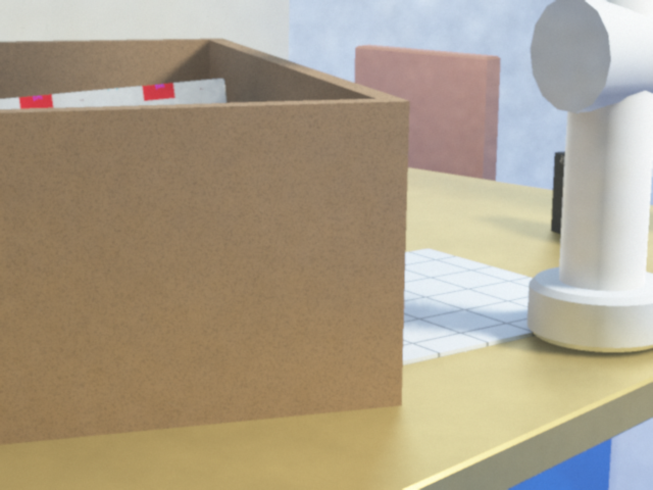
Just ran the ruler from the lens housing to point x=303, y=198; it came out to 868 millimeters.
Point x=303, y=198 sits 868 millimeters from the camera.
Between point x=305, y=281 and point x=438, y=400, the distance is 124 millimeters.
